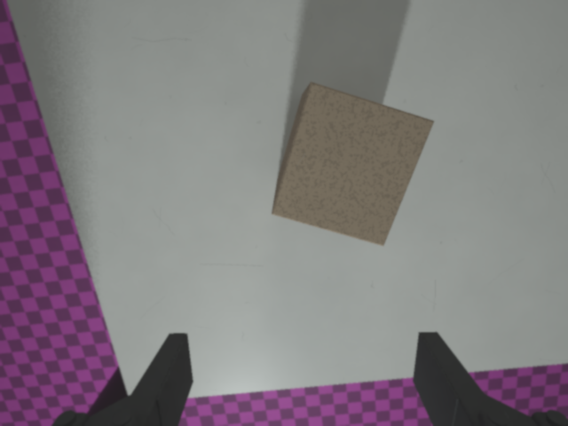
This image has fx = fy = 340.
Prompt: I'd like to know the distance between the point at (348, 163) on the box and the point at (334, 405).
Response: 118.8cm

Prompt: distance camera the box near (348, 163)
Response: 15.7cm

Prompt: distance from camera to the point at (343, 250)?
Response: 27.3cm

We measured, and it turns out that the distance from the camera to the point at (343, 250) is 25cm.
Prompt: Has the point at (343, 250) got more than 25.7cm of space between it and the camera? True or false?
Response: False

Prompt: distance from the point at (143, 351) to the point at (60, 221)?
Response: 76.7cm

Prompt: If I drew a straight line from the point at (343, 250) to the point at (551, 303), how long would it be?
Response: 16.8cm

